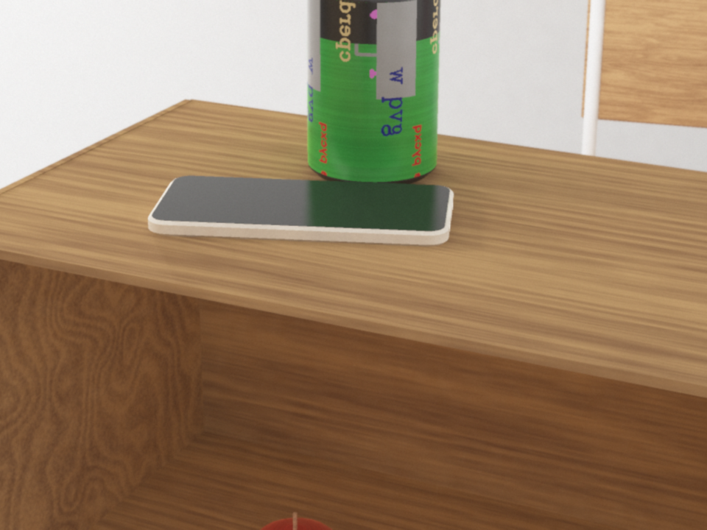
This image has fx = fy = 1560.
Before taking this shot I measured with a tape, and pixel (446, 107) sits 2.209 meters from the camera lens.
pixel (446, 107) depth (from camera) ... 2.209 meters
